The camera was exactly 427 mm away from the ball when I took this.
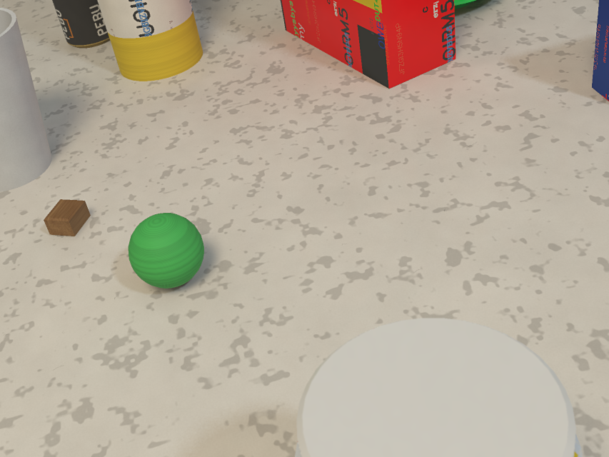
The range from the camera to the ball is 427 mm.
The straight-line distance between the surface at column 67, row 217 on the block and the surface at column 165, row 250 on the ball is 109 mm.
